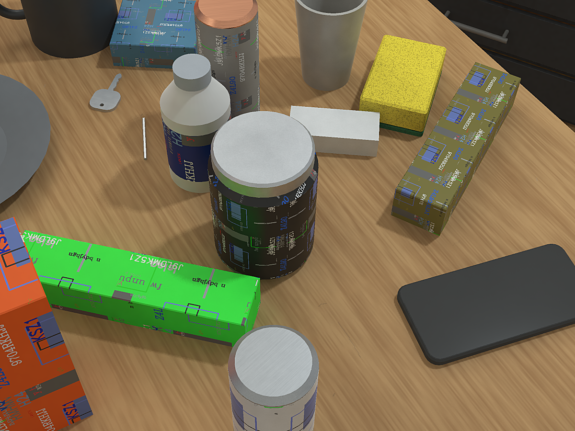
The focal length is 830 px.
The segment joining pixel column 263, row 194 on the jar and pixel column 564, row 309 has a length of 26 centimeters.
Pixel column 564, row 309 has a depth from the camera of 65 centimeters.
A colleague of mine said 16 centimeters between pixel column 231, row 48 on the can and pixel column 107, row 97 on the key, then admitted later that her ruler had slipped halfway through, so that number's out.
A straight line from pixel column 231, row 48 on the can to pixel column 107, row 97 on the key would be 17 centimeters long.
